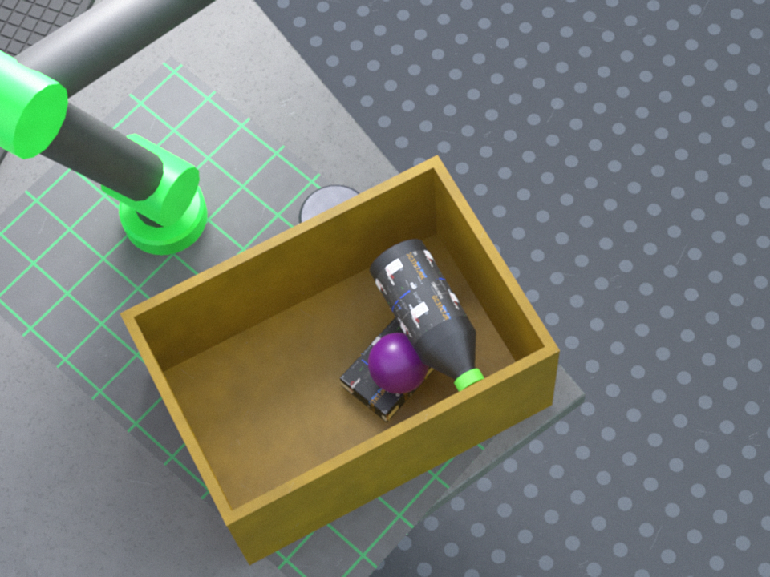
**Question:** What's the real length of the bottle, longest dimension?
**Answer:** 0.6 ft

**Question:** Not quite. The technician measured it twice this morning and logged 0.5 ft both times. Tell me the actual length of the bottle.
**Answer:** 0.5 ft

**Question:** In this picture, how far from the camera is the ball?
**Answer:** 4.9 ft

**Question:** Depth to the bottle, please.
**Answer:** 4.8 ft

